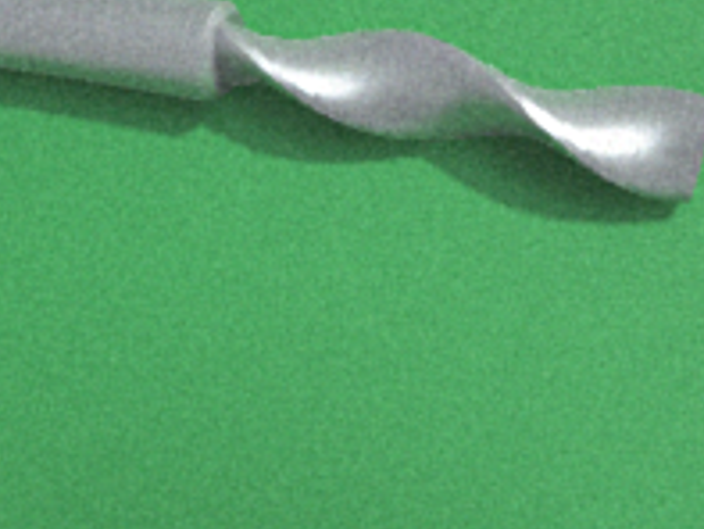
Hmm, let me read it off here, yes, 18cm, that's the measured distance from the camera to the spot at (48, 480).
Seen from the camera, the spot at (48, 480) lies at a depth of 18cm.
